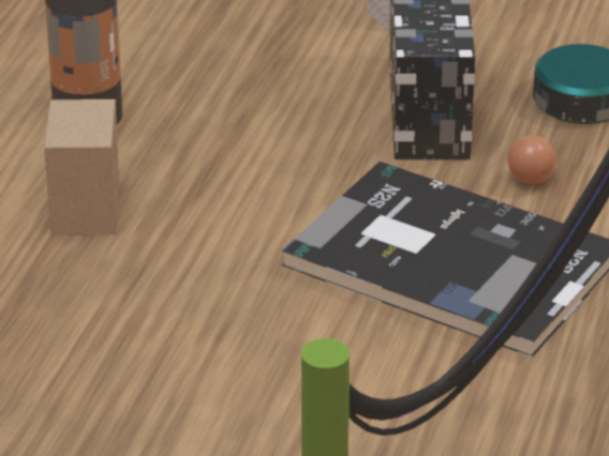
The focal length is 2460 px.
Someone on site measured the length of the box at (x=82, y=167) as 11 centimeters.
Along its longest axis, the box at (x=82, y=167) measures 11 centimeters.
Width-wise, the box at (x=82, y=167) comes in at 6 centimeters.
